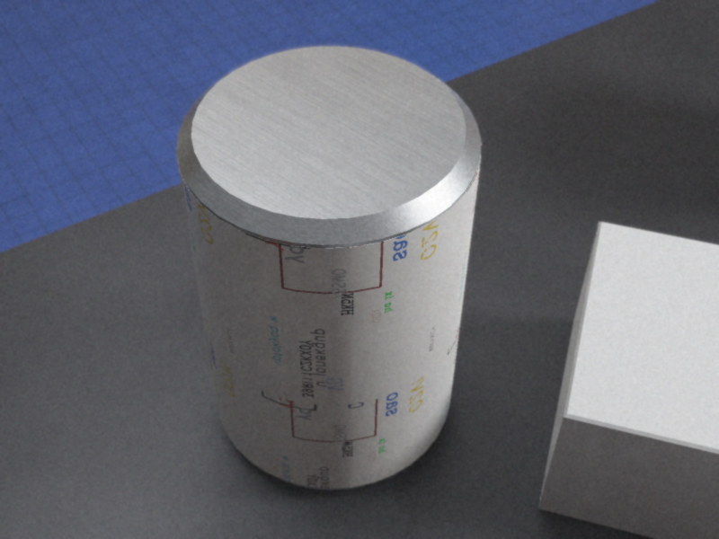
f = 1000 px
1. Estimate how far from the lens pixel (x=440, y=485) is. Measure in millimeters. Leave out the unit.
298
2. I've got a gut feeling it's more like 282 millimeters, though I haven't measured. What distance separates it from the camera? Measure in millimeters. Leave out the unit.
298
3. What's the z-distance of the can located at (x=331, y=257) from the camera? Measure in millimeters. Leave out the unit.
220
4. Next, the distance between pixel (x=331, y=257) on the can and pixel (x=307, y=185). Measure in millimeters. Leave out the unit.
18
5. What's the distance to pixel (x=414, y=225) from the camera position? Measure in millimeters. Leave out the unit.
222
